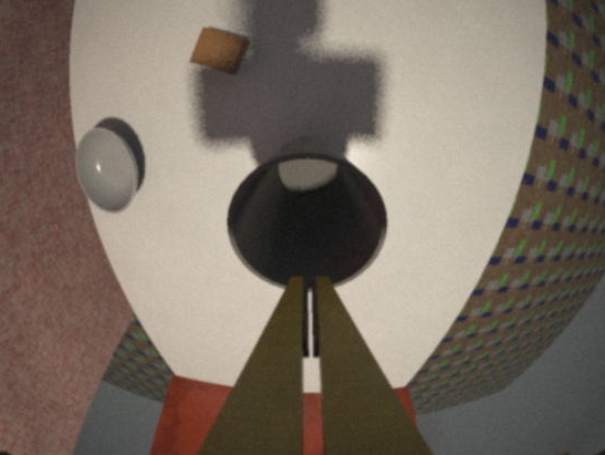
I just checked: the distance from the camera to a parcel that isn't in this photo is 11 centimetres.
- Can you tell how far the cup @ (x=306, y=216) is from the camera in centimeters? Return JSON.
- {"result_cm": 21}
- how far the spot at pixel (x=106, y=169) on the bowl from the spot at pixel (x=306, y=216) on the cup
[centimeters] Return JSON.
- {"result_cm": 23.9}
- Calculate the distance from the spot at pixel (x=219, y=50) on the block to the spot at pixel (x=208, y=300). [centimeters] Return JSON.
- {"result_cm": 30.2}
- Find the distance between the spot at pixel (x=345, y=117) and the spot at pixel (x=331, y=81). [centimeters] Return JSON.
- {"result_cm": 3.5}
